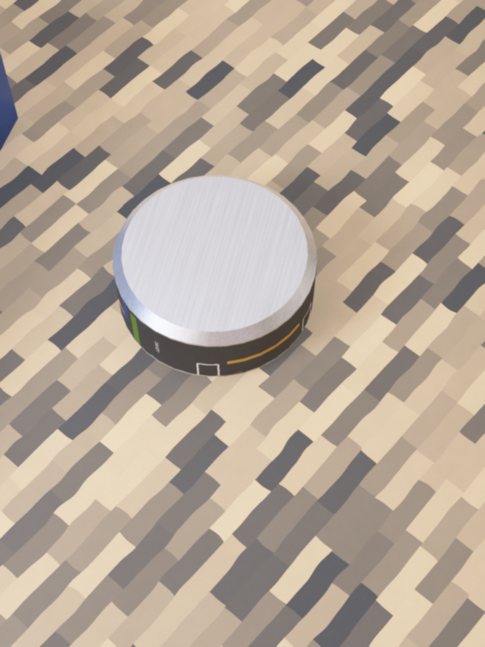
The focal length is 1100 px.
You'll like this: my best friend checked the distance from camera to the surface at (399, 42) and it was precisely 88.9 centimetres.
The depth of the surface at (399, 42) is 88.9 centimetres.
